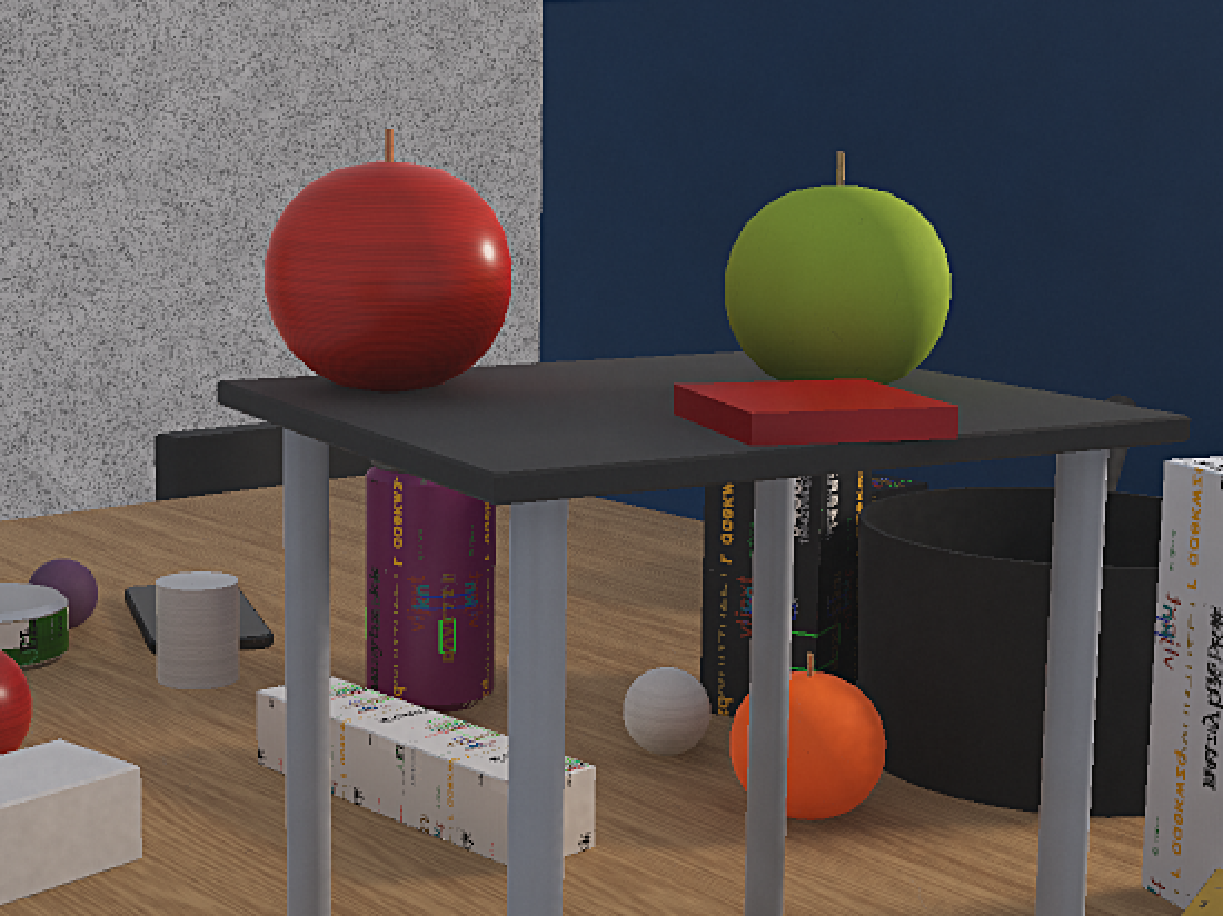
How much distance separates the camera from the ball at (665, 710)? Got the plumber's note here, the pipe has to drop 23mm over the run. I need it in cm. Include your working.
Physical size ≈ 4.1 cm
Edges: (635, 680), (697, 741)
Size in the image = √((697 − 635)² + (741 − 680)²) = 87 px
Focal length ≈ 2030 px
Depth = focal length × physical size / size in the image = 2030 × 4.1 / 87 = 95.7 cm
